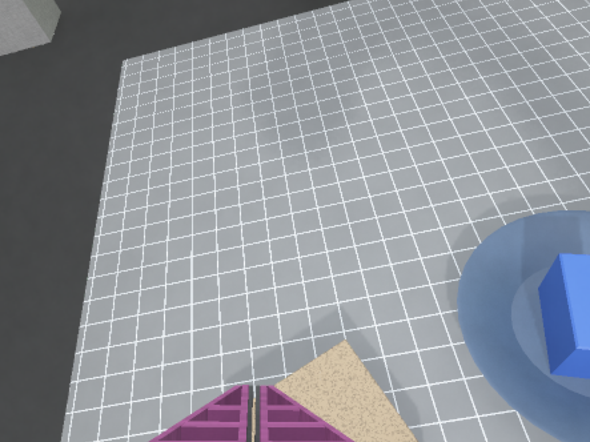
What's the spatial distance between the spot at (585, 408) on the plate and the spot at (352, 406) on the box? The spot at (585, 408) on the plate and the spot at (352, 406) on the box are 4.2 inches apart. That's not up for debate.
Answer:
4.2 inches.
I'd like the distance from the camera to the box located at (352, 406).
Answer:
8.4 inches.
